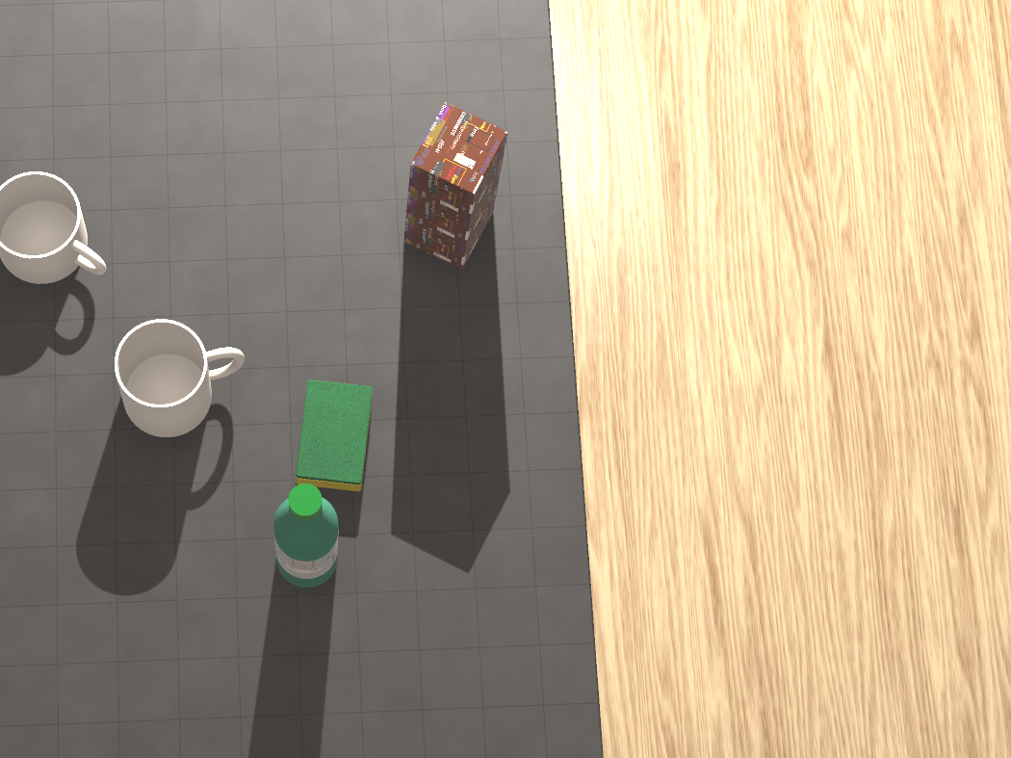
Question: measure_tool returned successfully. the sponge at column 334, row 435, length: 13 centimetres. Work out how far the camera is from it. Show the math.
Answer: Actual size ≈ 13.0 cm (your figure)
Opposite edges: (327, 488), (340, 383)
Apparent size = √((340 - 327)² + (488 - 383)²) = 106 px
Focal length ≈ 2480 px
Depth = focal length × actual size / apparent size = 2480 × 13.0 / 106 = 304.2 cm
